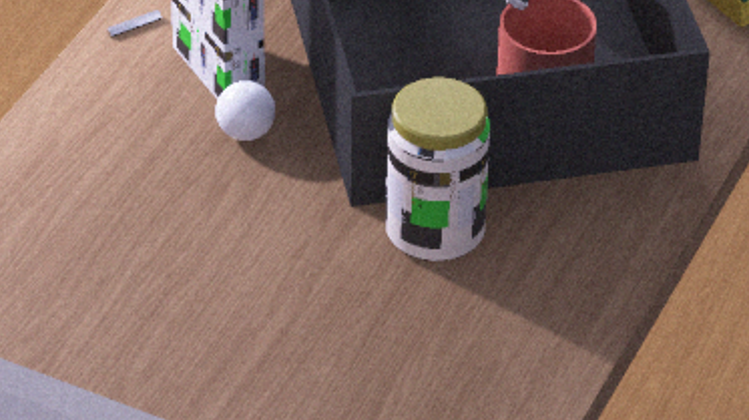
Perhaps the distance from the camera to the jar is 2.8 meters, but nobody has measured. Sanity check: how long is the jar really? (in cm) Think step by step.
Distance ≈ 243.2 cm
Edges: (435, 260), (440, 79)
Size in pixels = √((440 - 435)² + (260 - 79)²) = 181 px
Focal length ≈ 3030 px
Physical size = distance × size in pixels / focal length = 243.2 × 181 / 3030 = 14.5 cm
